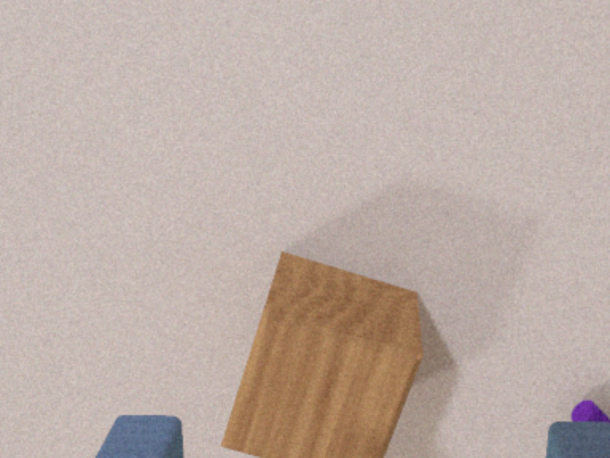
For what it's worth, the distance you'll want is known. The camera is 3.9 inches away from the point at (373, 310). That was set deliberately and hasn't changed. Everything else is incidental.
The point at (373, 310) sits 3.9 inches from the camera.
